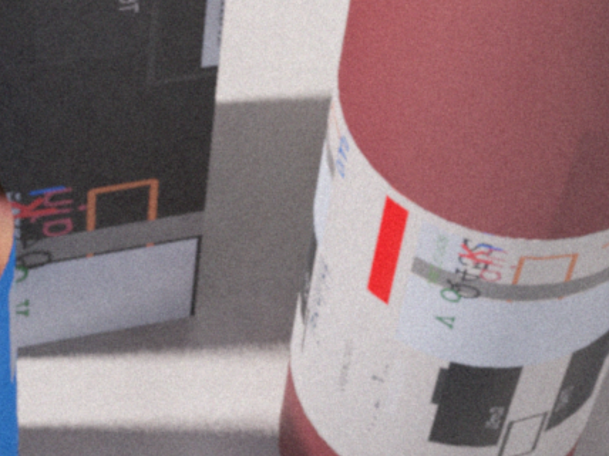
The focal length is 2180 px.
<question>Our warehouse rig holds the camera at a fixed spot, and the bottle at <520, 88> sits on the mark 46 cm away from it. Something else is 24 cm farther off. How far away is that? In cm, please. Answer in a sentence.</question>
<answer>That comes to 70 cm.</answer>
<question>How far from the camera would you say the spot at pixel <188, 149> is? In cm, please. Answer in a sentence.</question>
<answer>It's 60.3 cm away.</answer>
